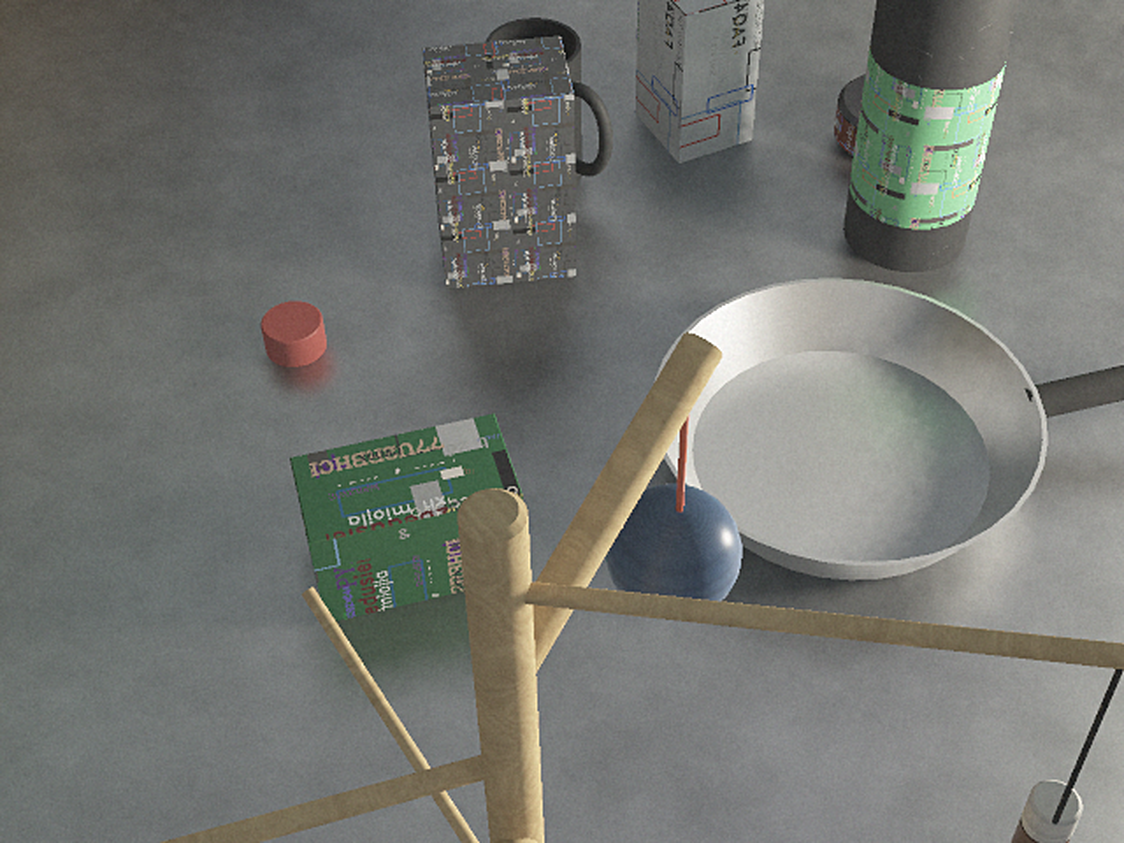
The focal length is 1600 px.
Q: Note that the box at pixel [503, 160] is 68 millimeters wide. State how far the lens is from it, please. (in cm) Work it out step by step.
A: Real span ≈ 6.8 cm (from the question)
Opposite edges: (435, 168), (573, 155)
Span in pixels = √((573 - 435)² + (168 - 155)²) = 139 px
Depth = focal length × real span / span in pixels = 1600 × 6.8 / 139 = 78.3 cm
